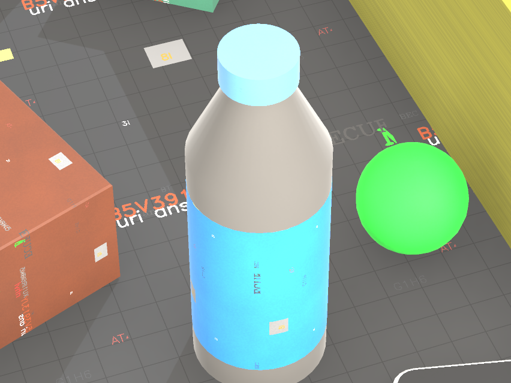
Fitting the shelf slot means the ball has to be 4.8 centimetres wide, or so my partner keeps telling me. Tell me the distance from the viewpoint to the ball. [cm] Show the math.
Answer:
Real size ~ 4.9 cm
Opposite edges: (355, 198), (468, 198)
Size in pixels = 468 - 355 = 113 px
Focal length ~ 1870 px
Depth = focal length * real size / size in pixels = 1870 * 4.9 / 113 = 81.1 cm
